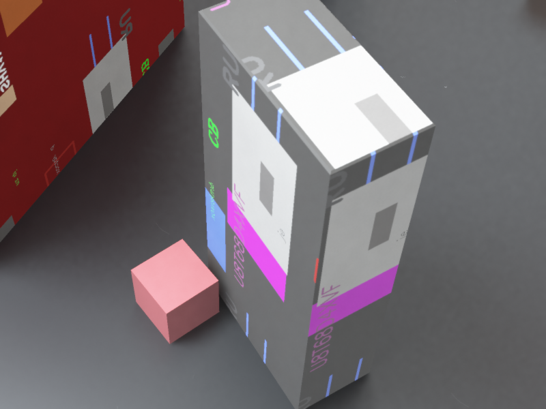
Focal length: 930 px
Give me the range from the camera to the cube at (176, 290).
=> Roughly 43.1 centimetres from the viewpoint.
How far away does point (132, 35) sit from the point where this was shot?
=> About 51.8 centimetres.
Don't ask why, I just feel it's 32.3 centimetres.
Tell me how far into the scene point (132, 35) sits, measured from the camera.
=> That's 51.8 centimetres.
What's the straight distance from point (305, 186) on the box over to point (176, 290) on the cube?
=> That's roughly 14.5 centimetres.
